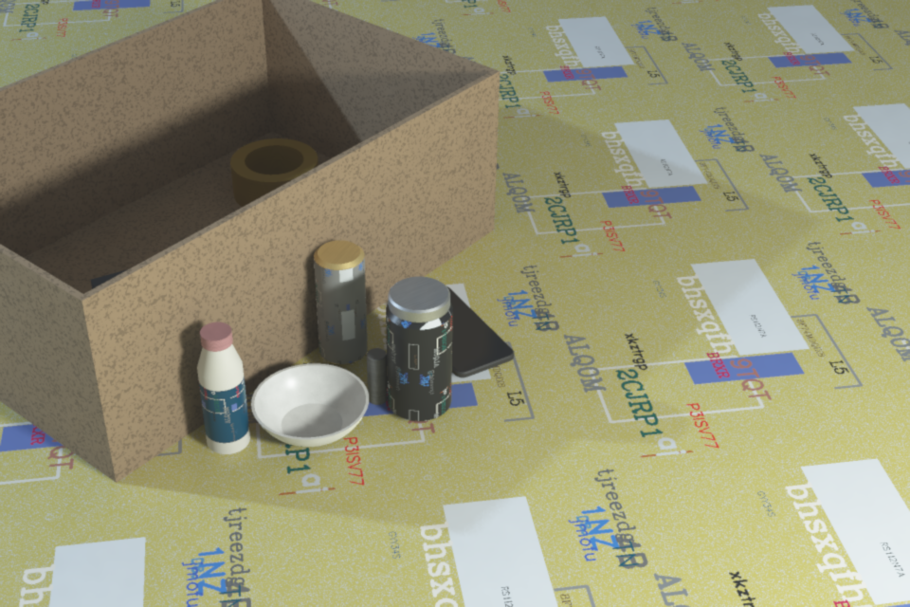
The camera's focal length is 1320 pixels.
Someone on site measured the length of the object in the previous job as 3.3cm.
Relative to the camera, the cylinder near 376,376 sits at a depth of 137cm.
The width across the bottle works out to 4cm.
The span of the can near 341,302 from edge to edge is 5cm.
